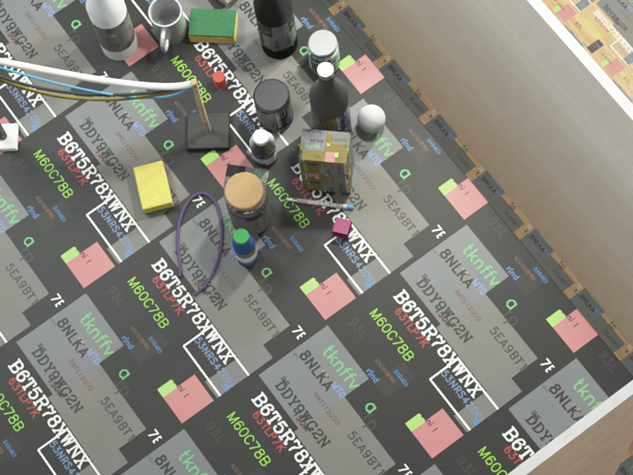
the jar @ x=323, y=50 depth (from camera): 3.5 m
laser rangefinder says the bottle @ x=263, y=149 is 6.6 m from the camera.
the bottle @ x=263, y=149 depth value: 6.6 m
